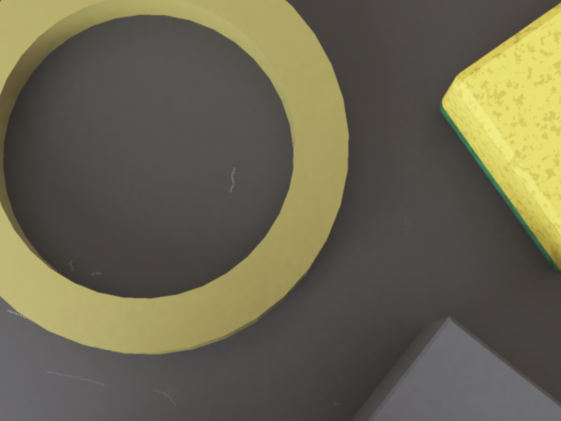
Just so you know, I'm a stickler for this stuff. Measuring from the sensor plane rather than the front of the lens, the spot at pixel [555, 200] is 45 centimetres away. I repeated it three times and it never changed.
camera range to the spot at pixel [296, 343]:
48.7 centimetres
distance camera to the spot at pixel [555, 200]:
45 centimetres
